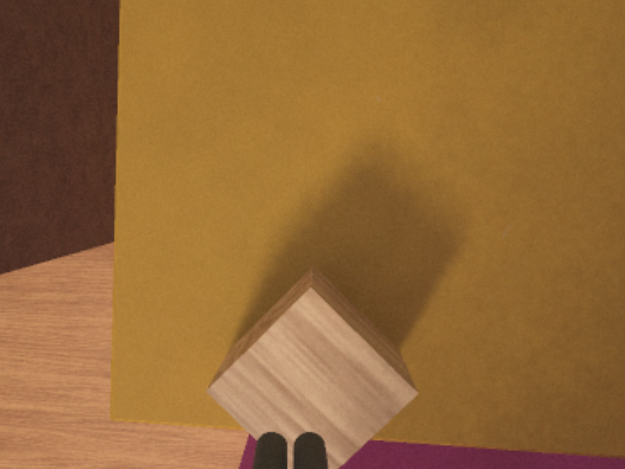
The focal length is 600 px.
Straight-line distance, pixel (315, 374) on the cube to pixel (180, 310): 72 millimetres.
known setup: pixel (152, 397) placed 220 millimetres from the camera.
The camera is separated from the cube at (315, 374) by 173 millimetres.
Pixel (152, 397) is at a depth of 220 millimetres.
